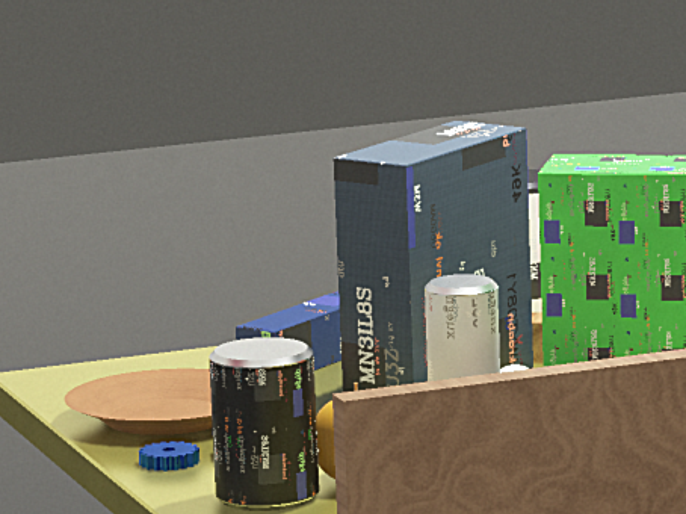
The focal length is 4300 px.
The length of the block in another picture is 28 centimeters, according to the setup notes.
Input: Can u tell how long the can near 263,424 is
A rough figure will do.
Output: 12 centimeters
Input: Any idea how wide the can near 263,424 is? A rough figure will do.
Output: 7 centimeters
